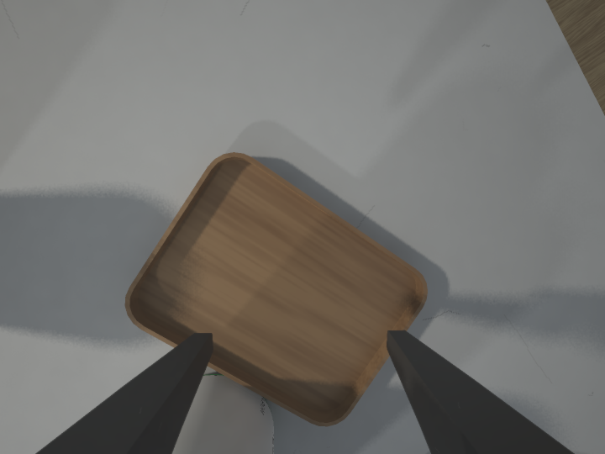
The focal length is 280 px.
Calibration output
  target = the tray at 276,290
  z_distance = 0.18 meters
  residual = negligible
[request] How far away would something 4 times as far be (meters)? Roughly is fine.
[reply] Going by the figure you gave, it's 0.72 meters.
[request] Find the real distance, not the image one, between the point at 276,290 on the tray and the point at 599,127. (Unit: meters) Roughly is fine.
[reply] It comes to 0.24 meters.
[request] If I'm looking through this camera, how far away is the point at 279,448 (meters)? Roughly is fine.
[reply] It's 0.19 meters away.
